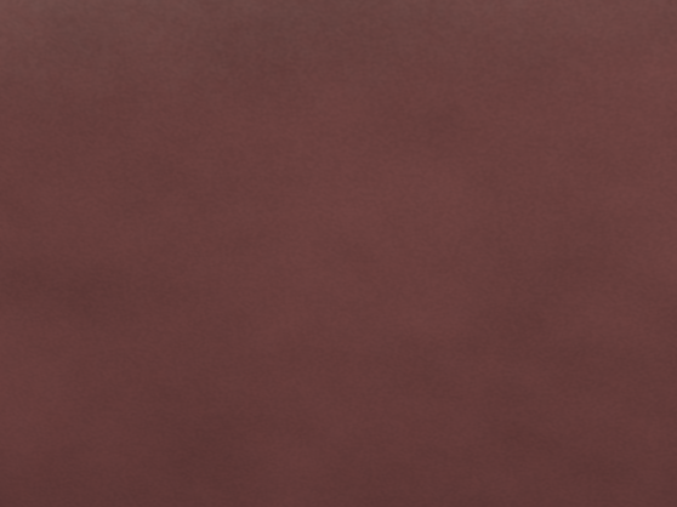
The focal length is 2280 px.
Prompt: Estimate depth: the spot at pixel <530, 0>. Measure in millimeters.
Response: 345

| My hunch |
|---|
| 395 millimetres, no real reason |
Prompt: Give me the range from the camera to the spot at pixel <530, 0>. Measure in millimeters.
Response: 345

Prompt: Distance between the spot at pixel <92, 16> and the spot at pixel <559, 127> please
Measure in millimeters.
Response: 76

